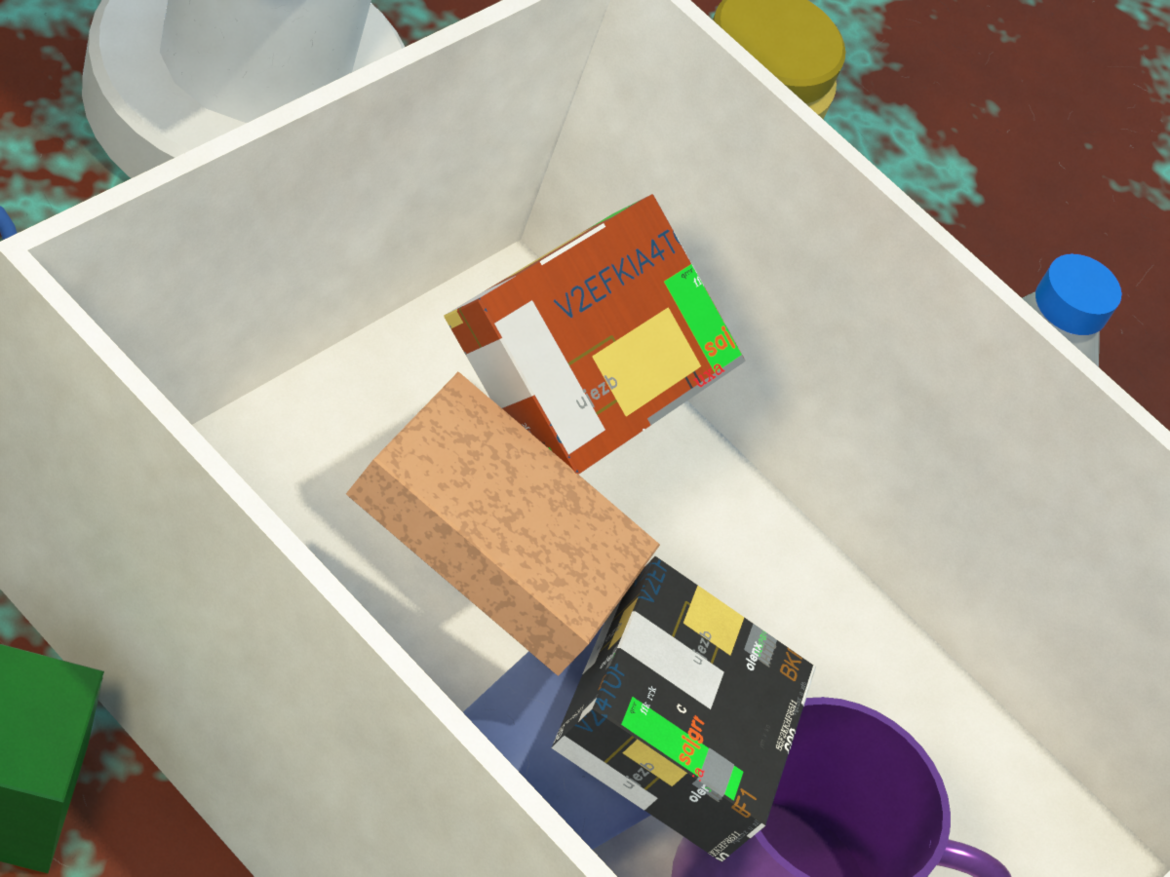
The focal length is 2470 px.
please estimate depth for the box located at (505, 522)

82.9 cm.

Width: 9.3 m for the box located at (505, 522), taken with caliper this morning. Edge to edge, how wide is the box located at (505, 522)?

That 9.3 m doesn't fit this picture. I'd estimate 9.3 cm.

